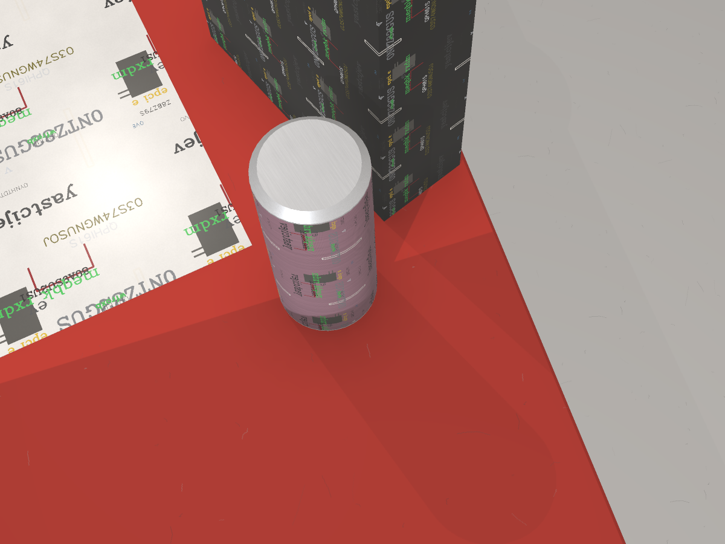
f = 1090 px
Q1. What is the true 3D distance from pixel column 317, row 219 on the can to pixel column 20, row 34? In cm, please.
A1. 30.3 cm

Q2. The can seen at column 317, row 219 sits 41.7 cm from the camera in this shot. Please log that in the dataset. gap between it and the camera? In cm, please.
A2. 41.7 cm

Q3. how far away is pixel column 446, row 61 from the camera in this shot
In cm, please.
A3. 46.1 cm

